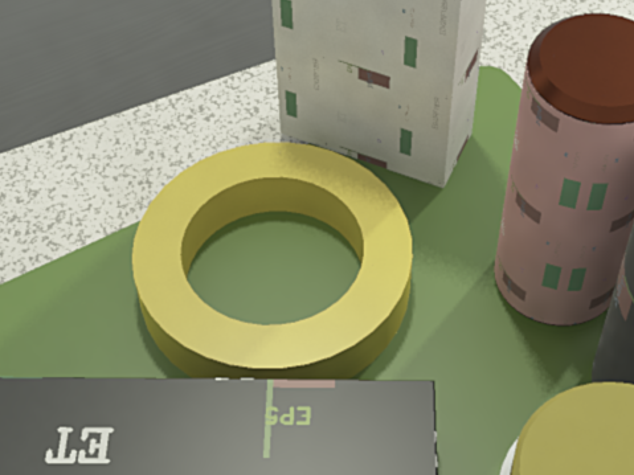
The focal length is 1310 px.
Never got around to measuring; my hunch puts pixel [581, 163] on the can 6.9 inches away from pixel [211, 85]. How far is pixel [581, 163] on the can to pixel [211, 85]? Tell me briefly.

My estimate is 9.1 inches.

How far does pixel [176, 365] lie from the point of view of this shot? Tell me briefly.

The camera is 21.1 inches from pixel [176, 365].

